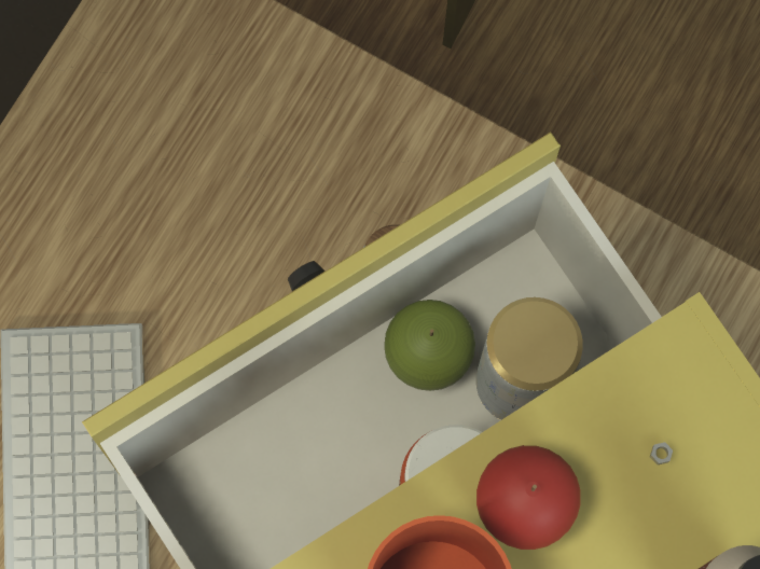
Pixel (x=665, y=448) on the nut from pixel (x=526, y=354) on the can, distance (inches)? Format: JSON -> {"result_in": 4.7}
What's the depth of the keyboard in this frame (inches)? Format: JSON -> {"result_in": 64}
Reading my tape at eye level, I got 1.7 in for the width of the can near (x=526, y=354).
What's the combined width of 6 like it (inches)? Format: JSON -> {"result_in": 10.2}
